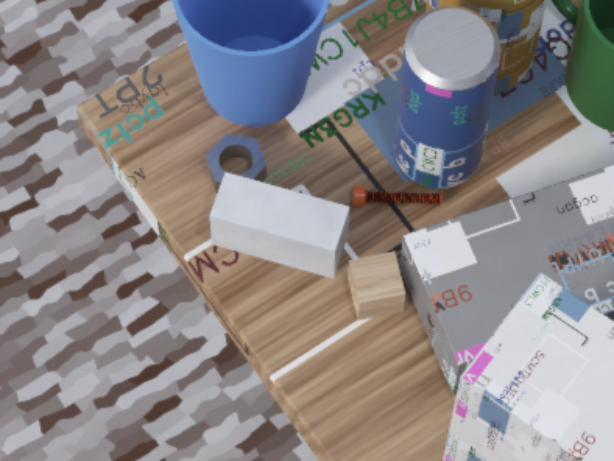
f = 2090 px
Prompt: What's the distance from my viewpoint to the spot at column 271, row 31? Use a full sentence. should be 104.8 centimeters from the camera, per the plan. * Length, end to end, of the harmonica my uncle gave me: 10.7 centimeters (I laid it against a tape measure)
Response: The spot at column 271, row 31 sits 128.9 centimeters from the camera.

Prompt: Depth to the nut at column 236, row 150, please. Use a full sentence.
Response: In camera coordinates, the nut at column 236, row 150 has a depth of 125.7 centimeters.

